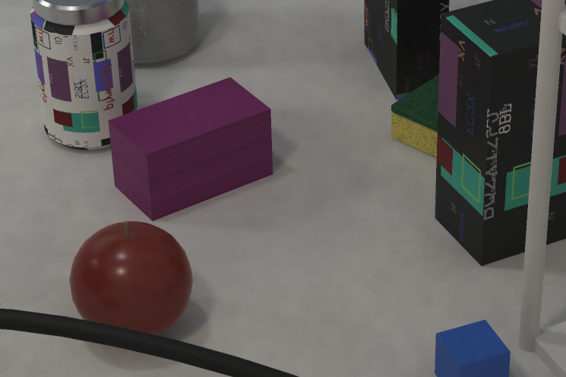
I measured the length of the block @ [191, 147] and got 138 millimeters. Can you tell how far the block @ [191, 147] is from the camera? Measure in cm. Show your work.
Actual size = 13.8 cm (your figure)
Opposite edges: (114, 176), (271, 120)
Apparent size = sqrt((271 - 114)^2 + (176 - 120)^2) = 167 px
Focal length ≈ 1770 px
Distance from the camera = focal length * actual size / apparent size = 1770 * 13.8 / 167 = 146.3 cm
